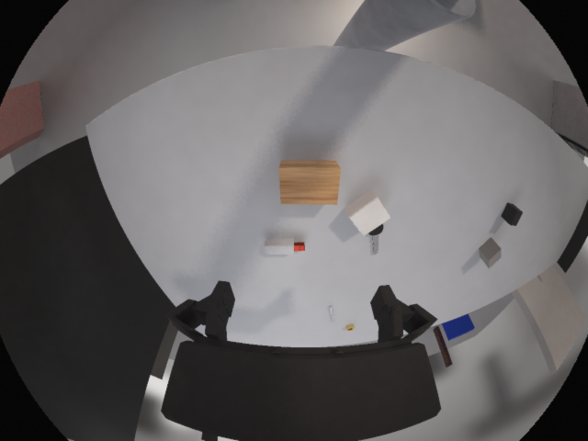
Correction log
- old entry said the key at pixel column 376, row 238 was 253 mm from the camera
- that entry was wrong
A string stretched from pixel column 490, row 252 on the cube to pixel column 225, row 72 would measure 438 mm.
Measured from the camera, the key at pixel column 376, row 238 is 216 mm away.
